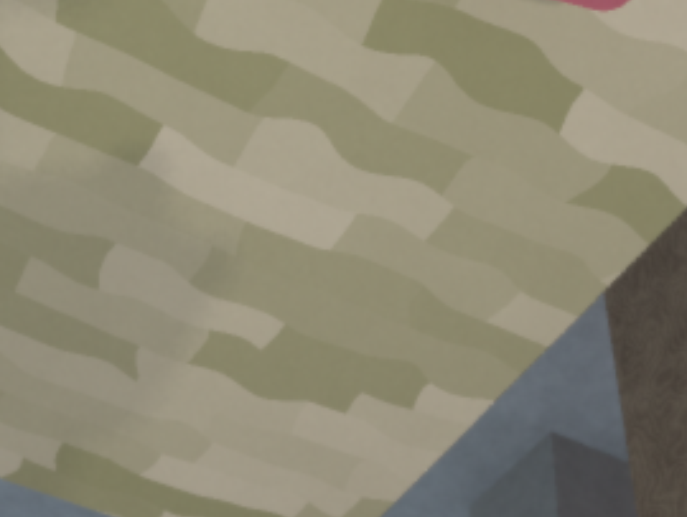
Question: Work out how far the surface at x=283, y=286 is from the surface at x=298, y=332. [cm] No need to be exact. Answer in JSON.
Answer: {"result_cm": 4}

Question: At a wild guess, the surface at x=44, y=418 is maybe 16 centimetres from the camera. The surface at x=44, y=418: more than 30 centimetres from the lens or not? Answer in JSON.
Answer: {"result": true}

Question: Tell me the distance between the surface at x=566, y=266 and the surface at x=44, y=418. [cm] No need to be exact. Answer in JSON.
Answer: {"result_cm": 36}

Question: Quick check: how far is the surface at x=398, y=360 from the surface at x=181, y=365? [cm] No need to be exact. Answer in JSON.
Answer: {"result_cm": 13}

